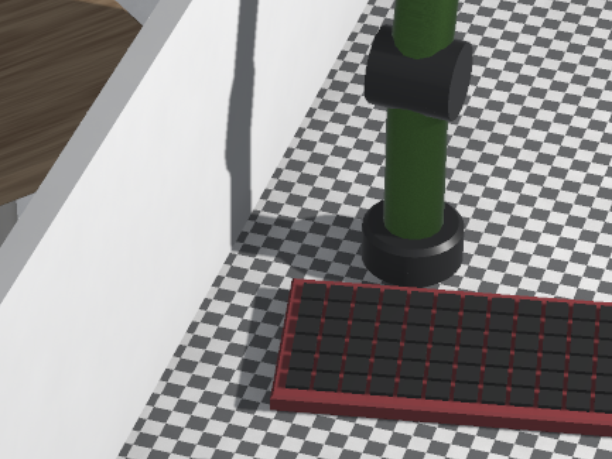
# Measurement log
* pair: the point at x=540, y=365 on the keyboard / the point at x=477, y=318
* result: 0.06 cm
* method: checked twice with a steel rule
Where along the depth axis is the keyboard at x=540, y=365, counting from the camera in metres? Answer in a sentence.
The camera is 2.14 metres from the keyboard at x=540, y=365.
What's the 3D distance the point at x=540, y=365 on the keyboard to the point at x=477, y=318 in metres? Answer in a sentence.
That 0.06 cm doesn't fit this picture. I'd estimate 0.06 metres.
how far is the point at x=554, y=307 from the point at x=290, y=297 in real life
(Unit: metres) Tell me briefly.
Just about 0.19 metres.
